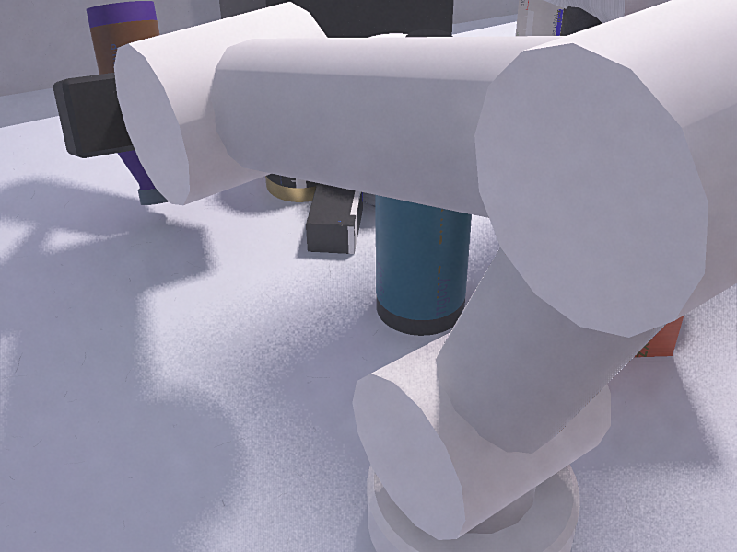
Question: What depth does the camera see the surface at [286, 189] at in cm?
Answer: 76.5

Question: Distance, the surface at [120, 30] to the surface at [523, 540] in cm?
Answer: 49

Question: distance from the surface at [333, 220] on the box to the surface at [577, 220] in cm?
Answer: 44.9

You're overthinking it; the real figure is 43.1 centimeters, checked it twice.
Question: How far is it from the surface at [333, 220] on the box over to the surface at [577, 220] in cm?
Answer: 43.1

